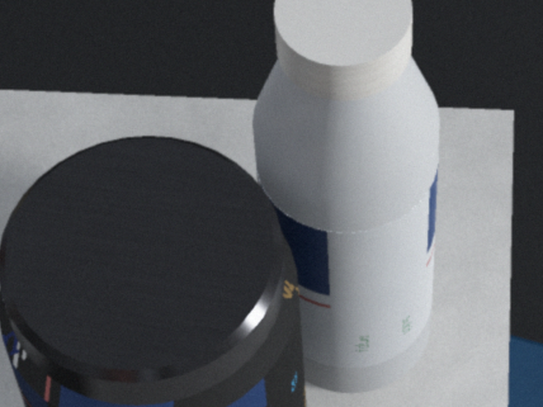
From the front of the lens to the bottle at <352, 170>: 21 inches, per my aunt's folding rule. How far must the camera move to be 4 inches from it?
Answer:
17 inches
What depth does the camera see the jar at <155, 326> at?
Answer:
about 20.2 inches
